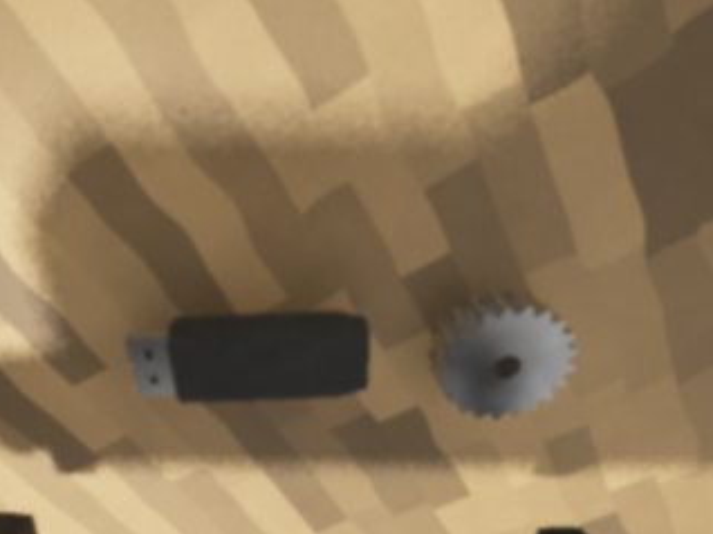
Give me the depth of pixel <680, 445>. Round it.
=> 12 centimetres
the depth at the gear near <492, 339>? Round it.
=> 9 centimetres
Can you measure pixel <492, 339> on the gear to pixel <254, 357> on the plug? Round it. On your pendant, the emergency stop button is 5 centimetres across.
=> 5 centimetres
